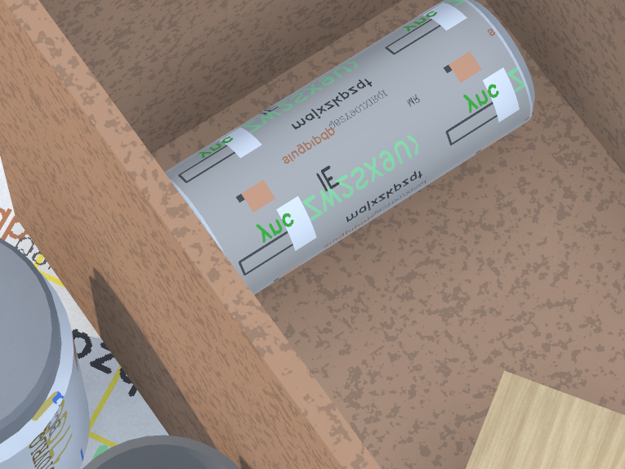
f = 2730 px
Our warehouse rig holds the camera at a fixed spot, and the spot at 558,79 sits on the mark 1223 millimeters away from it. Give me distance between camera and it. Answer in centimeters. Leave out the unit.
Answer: 122.3
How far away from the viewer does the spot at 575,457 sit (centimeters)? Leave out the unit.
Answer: 108.5
